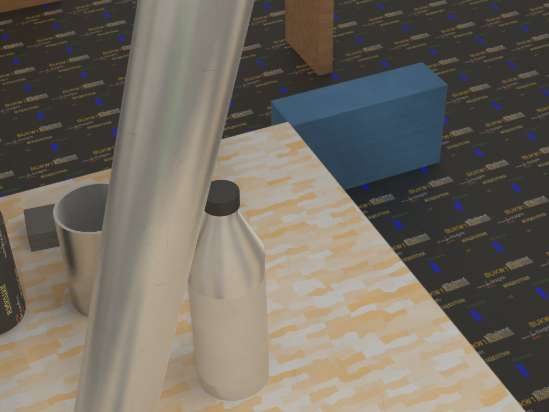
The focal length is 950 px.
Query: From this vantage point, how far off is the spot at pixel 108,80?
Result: around 2.842 m
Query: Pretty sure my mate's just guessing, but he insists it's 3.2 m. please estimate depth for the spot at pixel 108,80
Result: around 2.842 m
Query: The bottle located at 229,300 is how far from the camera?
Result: around 0.769 m
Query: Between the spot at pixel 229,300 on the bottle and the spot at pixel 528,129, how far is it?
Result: around 1.991 m
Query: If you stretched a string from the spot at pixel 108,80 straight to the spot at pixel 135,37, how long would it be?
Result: around 2.542 m
